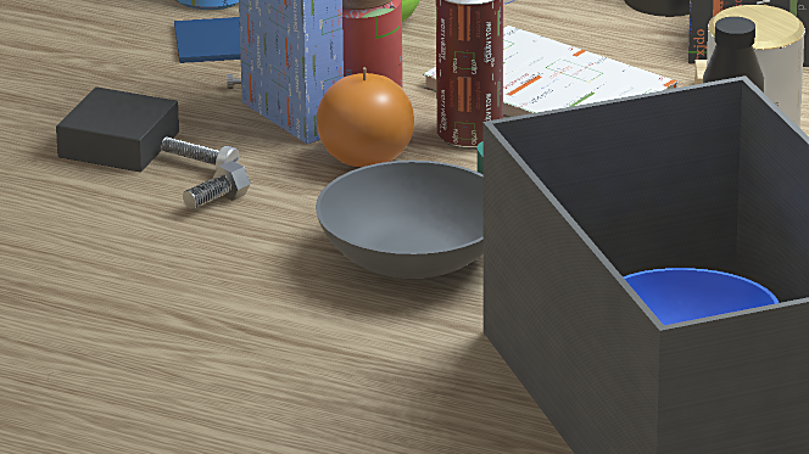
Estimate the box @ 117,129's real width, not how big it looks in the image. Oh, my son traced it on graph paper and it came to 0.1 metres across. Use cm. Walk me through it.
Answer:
True size = 10.0 cm, as given
Answer: 10.0 cm
